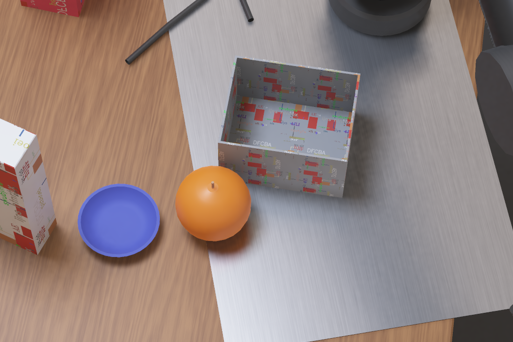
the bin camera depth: 1.58m.
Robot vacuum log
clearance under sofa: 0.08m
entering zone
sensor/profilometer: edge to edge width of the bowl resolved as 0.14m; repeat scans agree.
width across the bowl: 0.14m.
